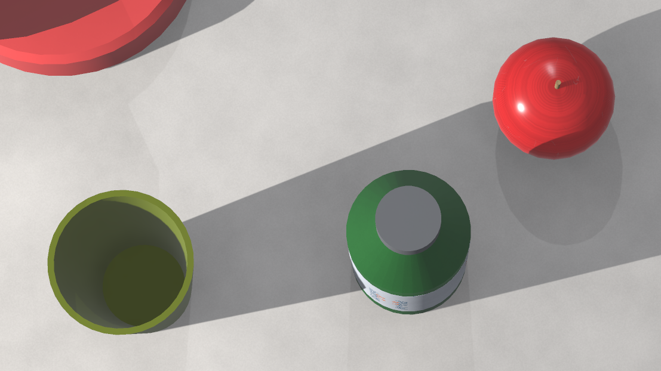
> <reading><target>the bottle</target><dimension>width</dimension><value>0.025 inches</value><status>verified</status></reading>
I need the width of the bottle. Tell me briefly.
About 2.2 inches, going by the photo. Is 0.025 inches a typo?
